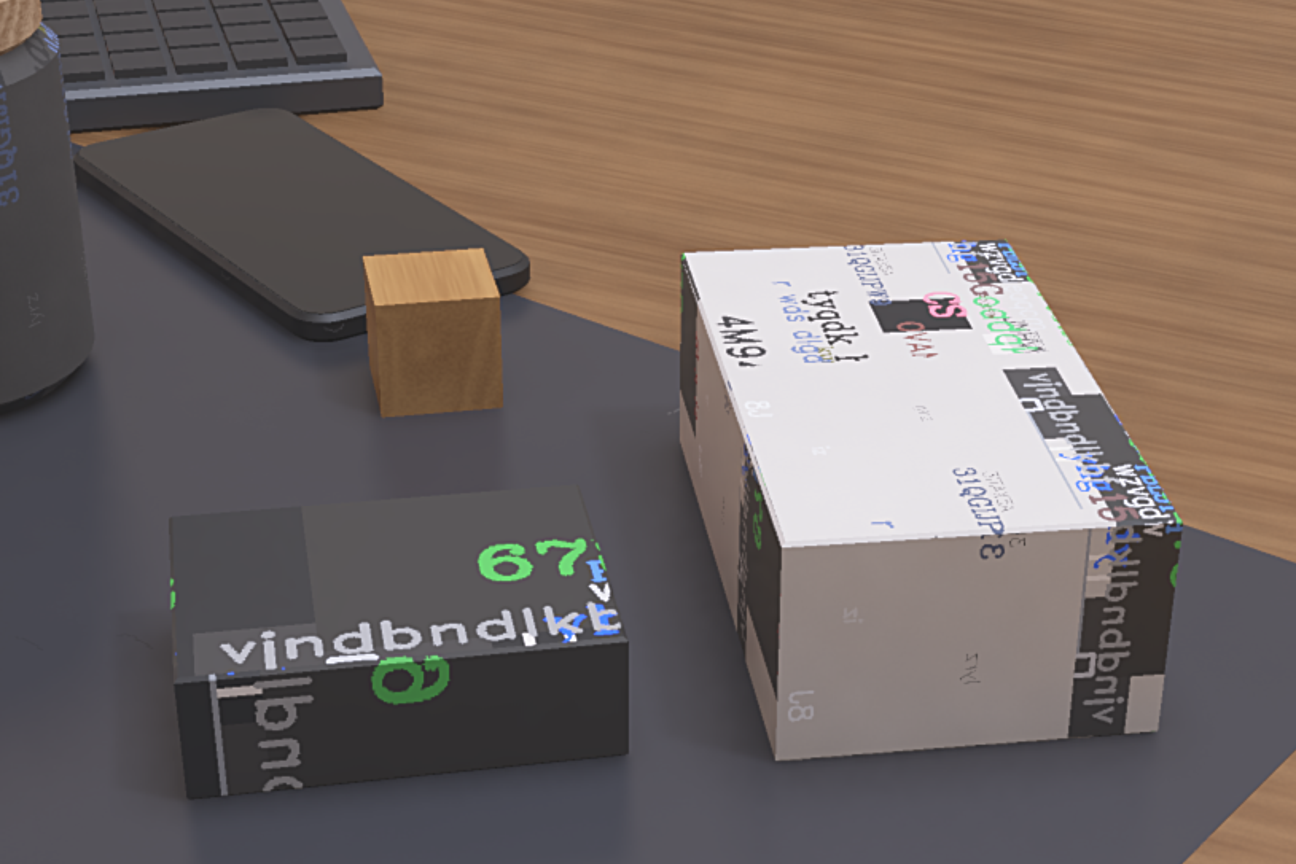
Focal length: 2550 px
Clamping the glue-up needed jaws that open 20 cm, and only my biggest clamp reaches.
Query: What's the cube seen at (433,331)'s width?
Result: About 3.2 cm
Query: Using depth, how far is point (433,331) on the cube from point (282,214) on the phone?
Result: About 12.2 cm
